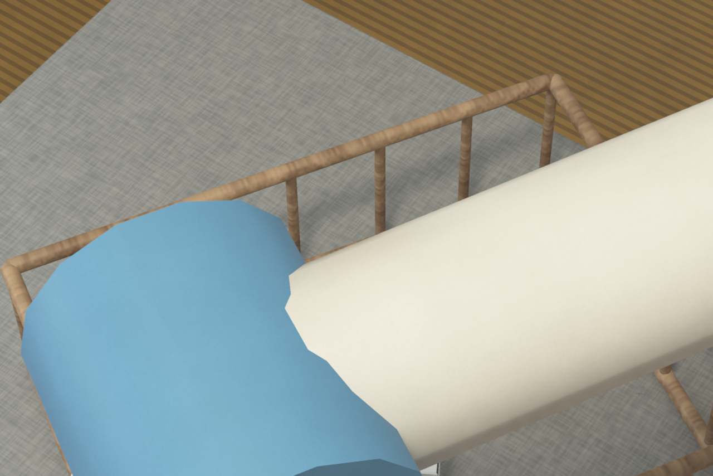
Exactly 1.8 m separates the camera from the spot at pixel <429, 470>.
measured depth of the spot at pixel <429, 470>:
1.8 m.
